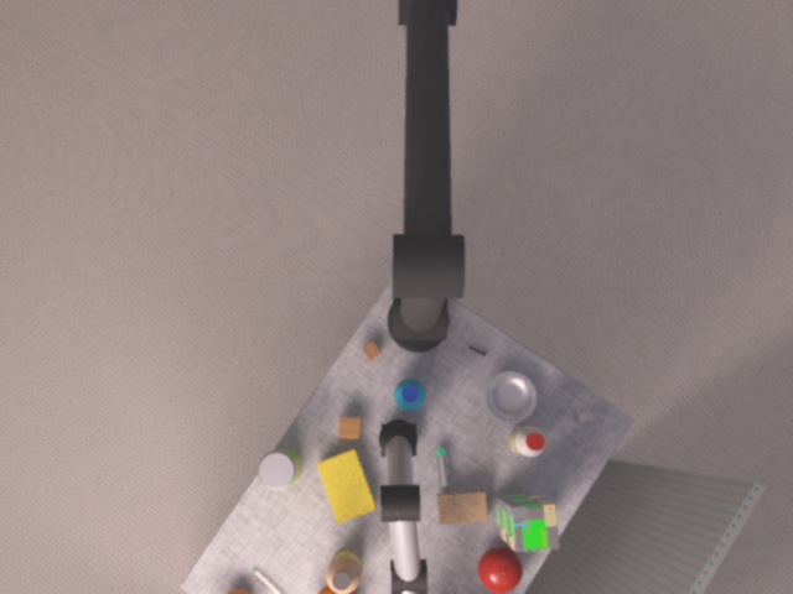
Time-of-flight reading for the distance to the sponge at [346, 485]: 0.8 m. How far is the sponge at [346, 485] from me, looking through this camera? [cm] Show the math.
Distance ≈ 80.0 cm (given)
So the depth is 80.0 cm.
